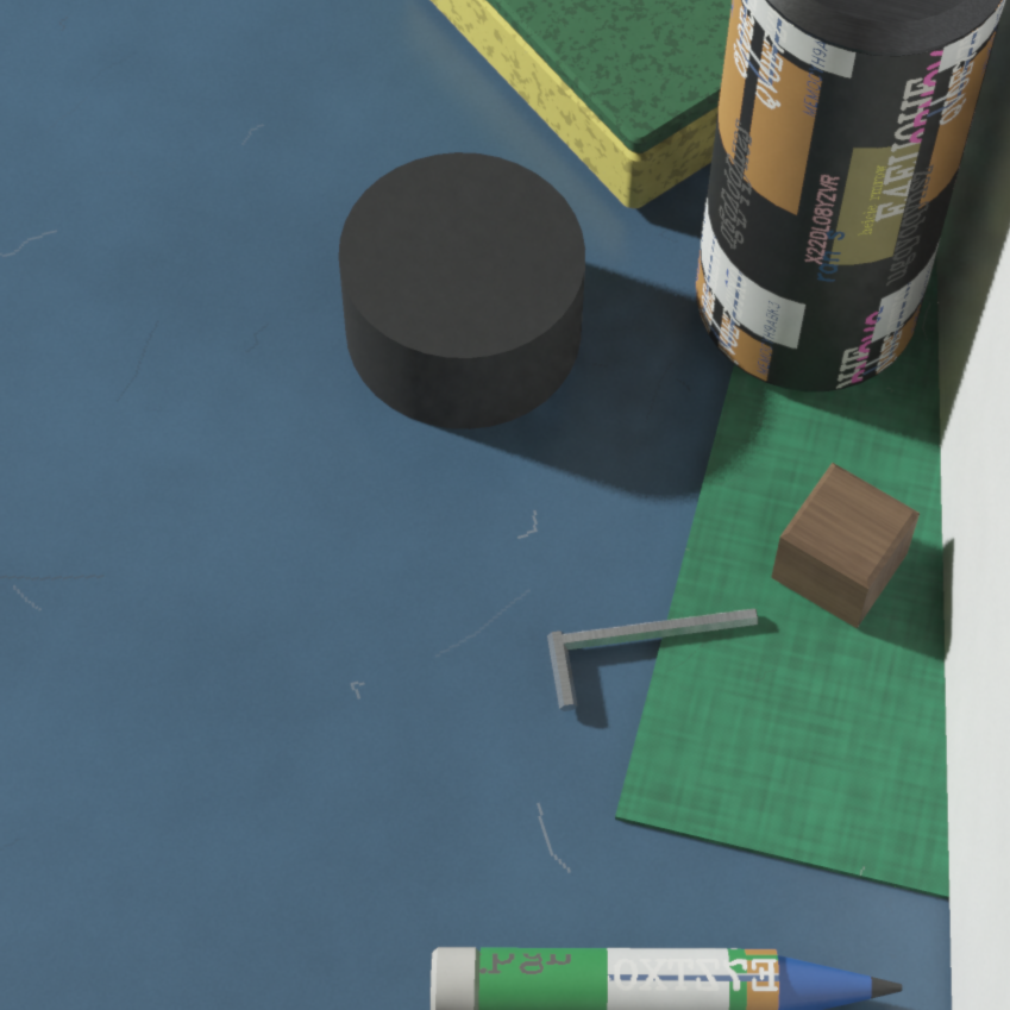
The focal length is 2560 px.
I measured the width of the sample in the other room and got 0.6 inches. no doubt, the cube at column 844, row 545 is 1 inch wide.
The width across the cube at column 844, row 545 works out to 1 inch.
